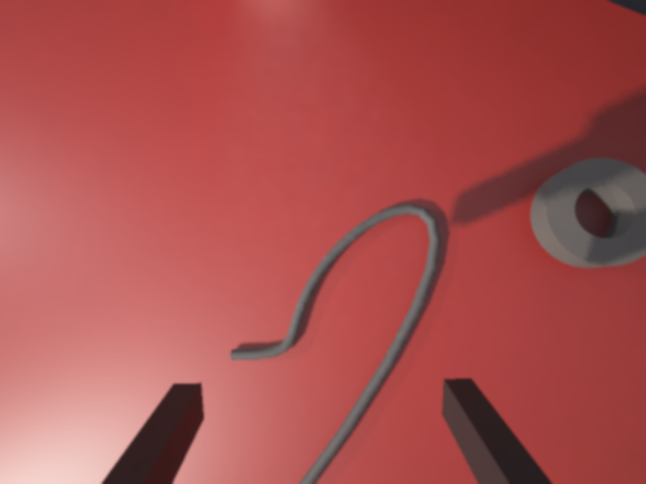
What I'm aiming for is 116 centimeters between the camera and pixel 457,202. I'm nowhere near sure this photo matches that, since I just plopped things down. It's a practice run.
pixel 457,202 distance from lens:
23 centimeters.
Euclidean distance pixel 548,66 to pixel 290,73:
17 centimeters.
